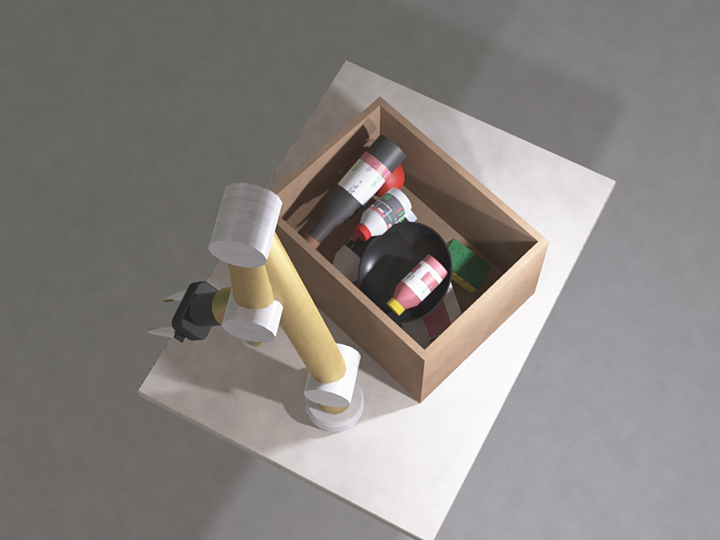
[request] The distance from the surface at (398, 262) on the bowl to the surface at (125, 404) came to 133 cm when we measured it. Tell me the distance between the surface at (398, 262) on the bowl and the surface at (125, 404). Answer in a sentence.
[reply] The stated value is 133 cm.
